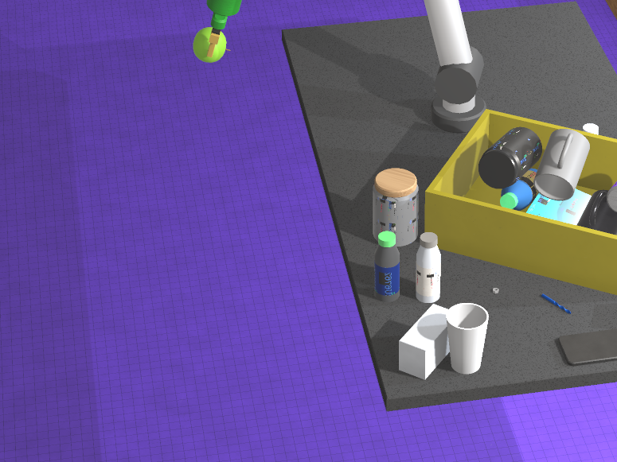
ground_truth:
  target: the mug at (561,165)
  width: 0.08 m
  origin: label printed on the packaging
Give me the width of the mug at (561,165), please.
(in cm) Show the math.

Physical size ≈ 8.0 cm (from the question)
Answer: 8.0 cm
